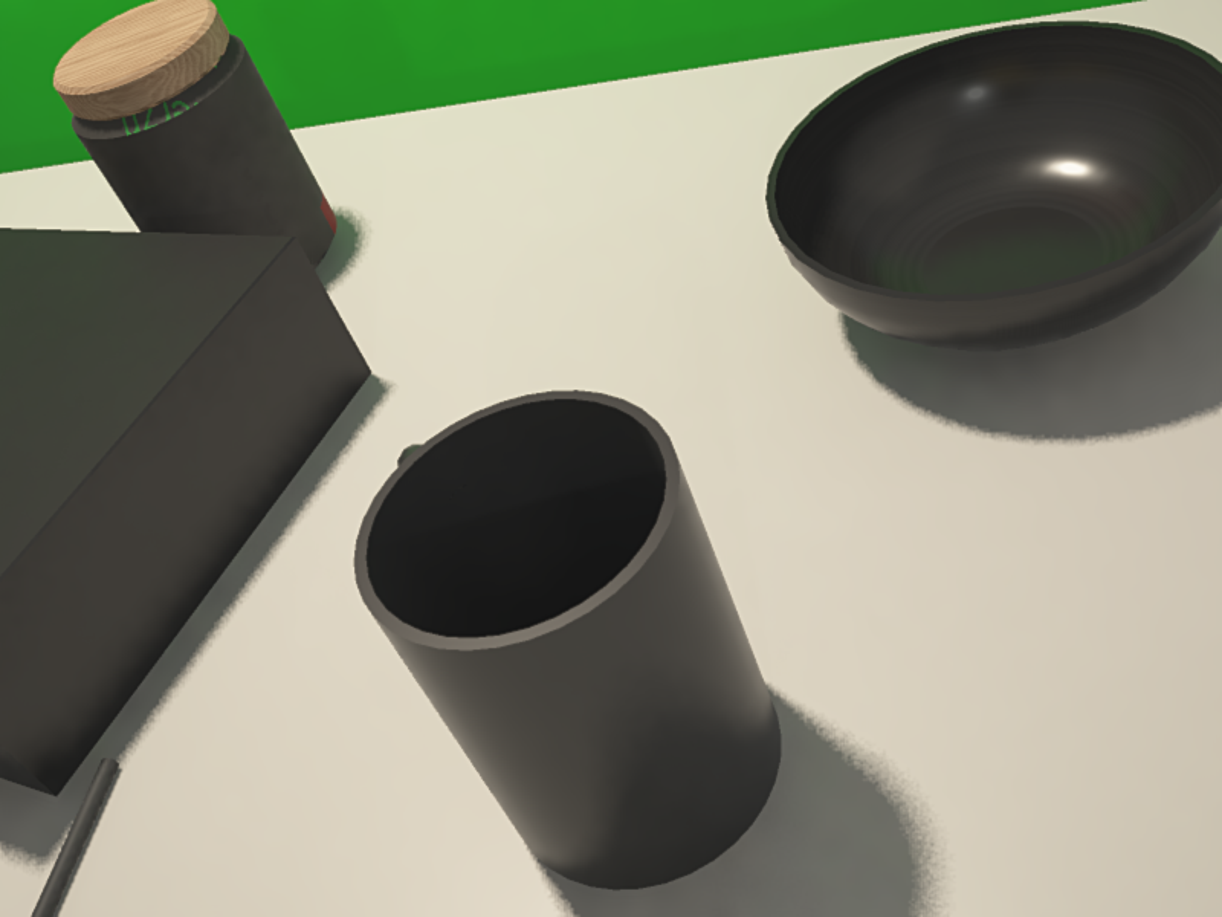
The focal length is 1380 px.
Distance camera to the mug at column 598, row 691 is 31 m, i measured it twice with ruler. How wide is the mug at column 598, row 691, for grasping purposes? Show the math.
31 m can't be right, so I'll go by the picture.
Distance from the camera ~ 31.0 cm
Edges: (431, 701), (726, 587)
Span in pixels = sqrt((726 - 431)**2 + (701 - 587)**2) = 316 px
True span = distance from the camera * span in pixels / focal length = 31.0 * 316 / 1380 = 7.1 cm
